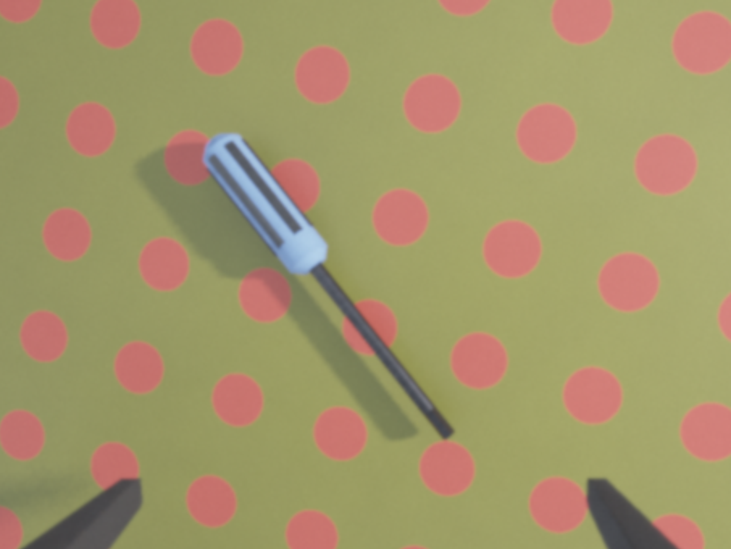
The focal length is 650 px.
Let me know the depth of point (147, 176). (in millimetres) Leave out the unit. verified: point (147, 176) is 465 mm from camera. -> 465
